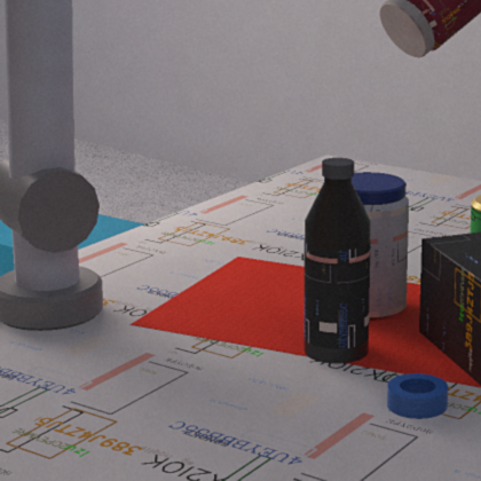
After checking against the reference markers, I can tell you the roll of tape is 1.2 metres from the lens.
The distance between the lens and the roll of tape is 1.2 metres.
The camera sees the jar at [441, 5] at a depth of 1.567 metres.
